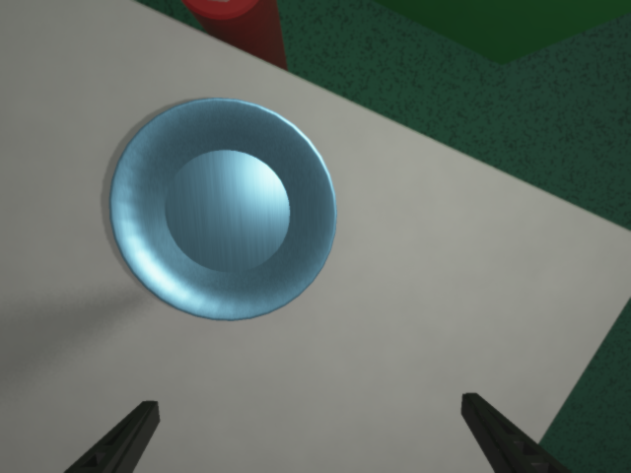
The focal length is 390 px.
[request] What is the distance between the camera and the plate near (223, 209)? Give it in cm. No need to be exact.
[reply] 40 cm
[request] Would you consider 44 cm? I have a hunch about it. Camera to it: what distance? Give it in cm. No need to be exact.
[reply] 40 cm
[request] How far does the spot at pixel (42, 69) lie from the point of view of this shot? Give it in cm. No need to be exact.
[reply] 37 cm
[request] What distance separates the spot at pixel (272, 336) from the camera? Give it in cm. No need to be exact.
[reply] 44 cm
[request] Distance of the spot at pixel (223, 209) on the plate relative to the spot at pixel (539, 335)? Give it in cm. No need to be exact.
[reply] 38 cm
